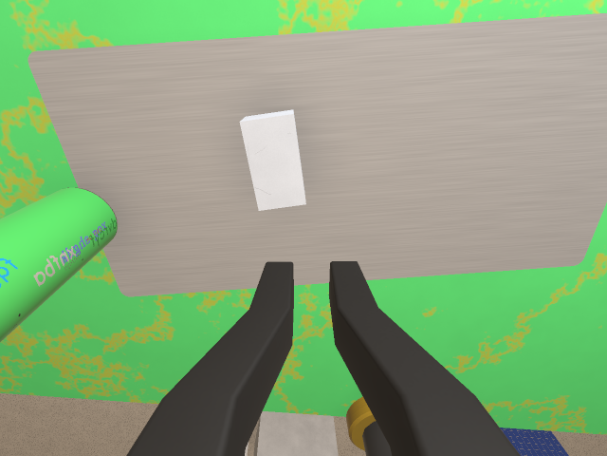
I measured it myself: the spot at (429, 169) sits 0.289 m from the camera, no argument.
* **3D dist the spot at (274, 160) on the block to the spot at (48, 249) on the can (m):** 0.174
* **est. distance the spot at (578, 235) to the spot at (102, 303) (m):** 0.525
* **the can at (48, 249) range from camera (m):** 0.217
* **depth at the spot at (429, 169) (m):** 0.289
